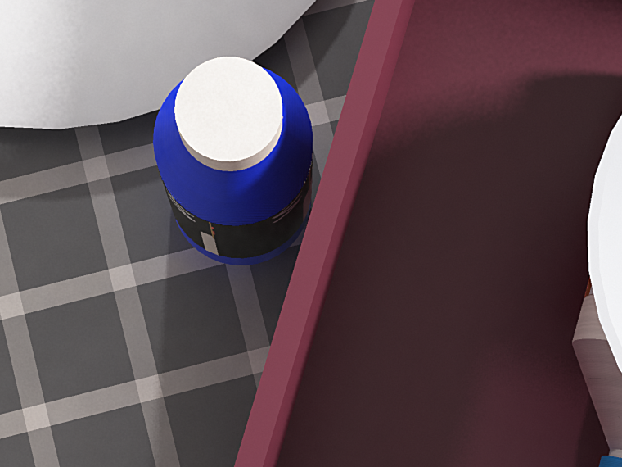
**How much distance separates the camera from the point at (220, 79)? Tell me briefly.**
Depth: 54 cm.

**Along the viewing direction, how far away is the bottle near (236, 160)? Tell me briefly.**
Depth: 53.6 cm.

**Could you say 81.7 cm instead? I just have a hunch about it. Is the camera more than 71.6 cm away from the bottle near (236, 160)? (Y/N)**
N.

